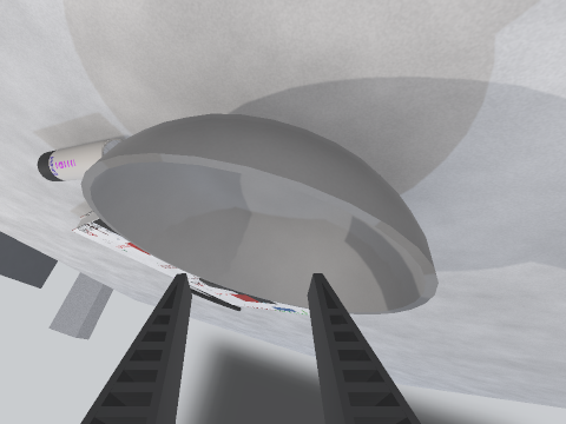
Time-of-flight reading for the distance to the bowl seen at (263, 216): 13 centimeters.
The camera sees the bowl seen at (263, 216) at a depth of 13 centimeters.
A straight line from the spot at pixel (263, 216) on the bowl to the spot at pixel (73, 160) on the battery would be 8 centimeters long.
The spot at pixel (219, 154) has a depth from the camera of 5 centimeters.
